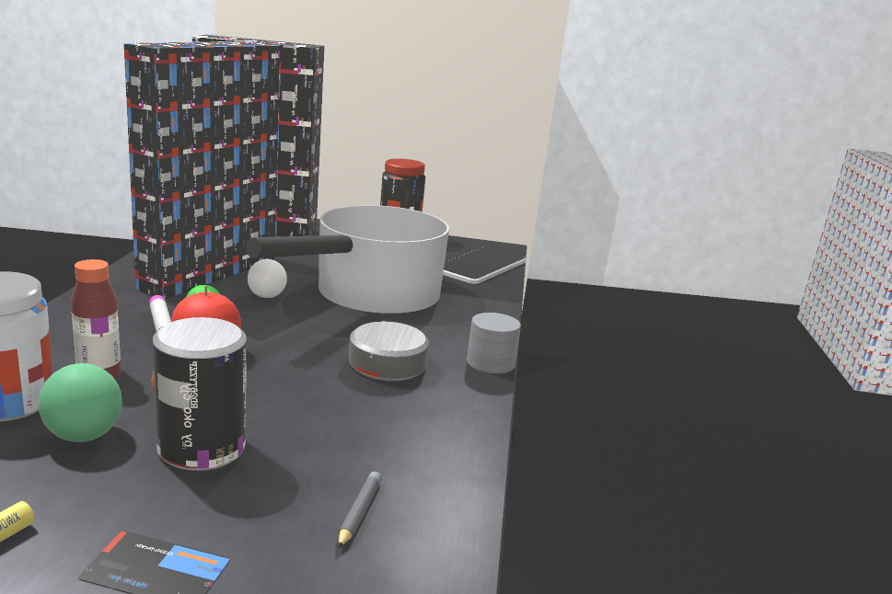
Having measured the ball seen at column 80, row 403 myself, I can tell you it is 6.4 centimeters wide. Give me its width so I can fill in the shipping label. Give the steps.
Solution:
Actual size = 6.4 cm (from the question)
Answer: 6.4 cm
